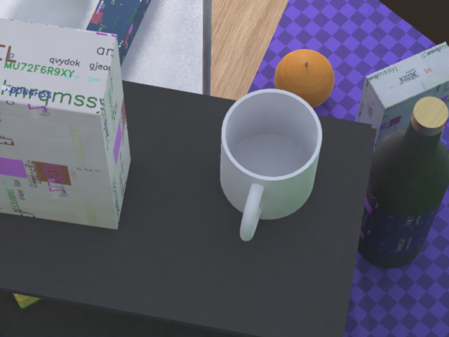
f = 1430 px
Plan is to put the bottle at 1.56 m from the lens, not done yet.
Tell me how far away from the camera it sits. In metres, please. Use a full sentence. The range from the camera to the bottle is 1.31 m.
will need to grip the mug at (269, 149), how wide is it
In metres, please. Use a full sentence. For the mug at (269, 149), the width is 0.08 m.
